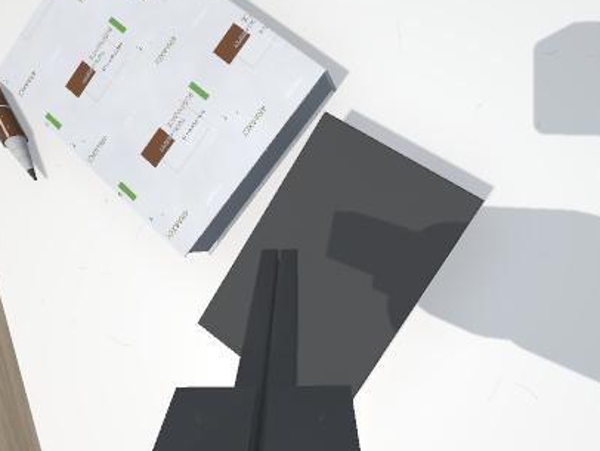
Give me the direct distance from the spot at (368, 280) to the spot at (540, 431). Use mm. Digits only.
115

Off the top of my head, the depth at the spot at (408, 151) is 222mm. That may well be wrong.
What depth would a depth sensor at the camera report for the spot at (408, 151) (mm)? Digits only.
218

